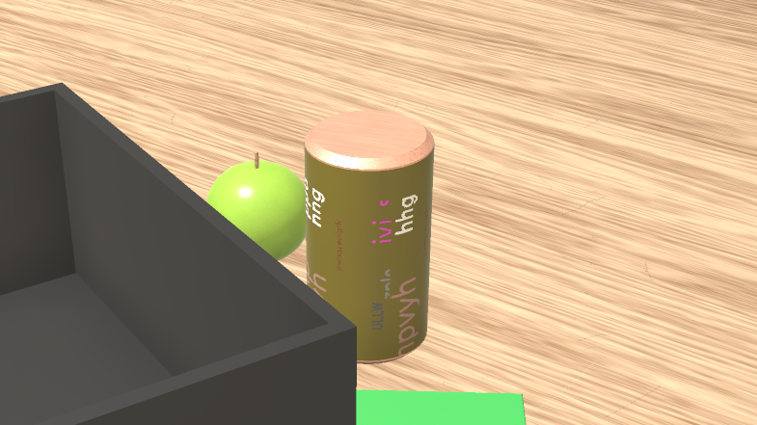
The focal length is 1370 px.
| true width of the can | 64mm |
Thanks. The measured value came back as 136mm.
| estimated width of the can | 136mm |
